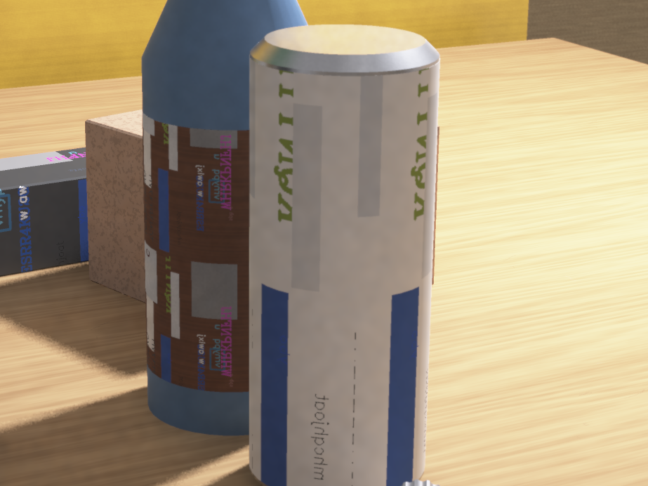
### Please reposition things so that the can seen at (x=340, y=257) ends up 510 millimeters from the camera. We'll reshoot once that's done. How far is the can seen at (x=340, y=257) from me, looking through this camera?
The camera is 452 millimeters from the can seen at (x=340, y=257).

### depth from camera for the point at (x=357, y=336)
That's 460 millimeters.

